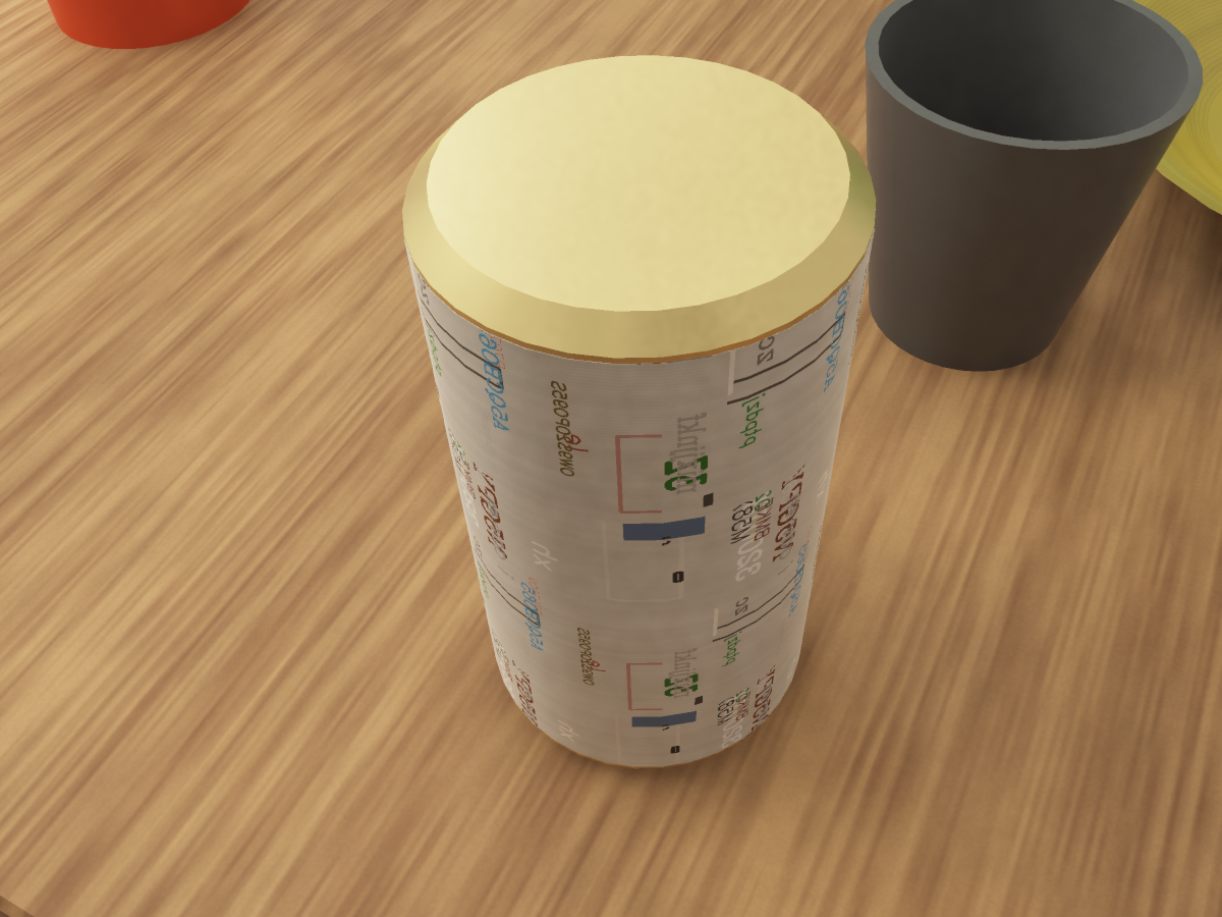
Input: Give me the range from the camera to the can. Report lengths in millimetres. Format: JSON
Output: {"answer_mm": 143}
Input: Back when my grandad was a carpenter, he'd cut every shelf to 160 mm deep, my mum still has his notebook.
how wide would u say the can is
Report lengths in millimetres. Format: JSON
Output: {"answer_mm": 62}
